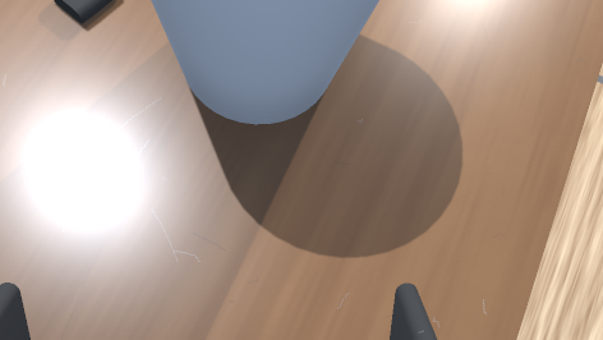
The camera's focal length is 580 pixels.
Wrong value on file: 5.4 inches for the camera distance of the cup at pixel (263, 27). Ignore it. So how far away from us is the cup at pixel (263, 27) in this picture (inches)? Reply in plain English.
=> Approximately 6 inches.
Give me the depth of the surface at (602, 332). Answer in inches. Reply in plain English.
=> Estimated at 8.2 inches.
